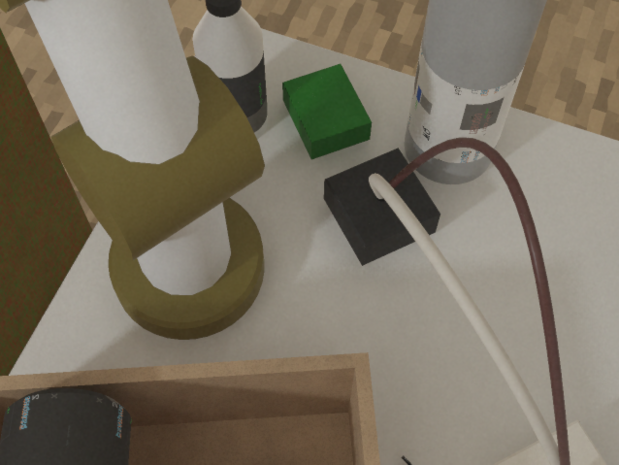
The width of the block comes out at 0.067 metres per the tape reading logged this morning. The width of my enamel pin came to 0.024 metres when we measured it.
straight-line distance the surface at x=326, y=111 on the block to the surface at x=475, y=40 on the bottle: 0.221 metres
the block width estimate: 0.067 metres
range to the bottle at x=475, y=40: 0.671 metres
